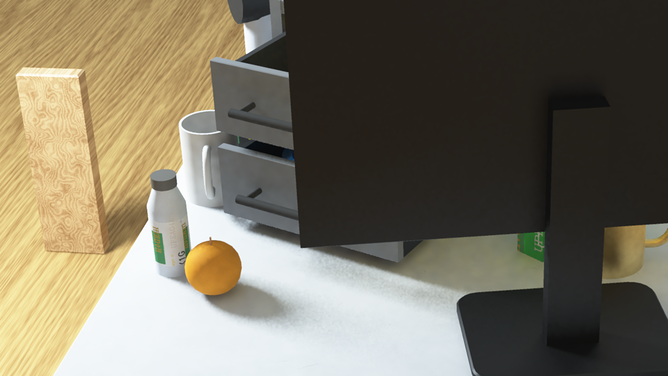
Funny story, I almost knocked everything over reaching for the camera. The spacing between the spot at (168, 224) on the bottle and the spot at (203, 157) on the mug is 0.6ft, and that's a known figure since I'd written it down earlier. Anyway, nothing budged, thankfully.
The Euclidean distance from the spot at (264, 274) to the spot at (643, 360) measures 1.8ft.
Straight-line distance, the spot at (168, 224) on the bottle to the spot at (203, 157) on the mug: 0.6ft.
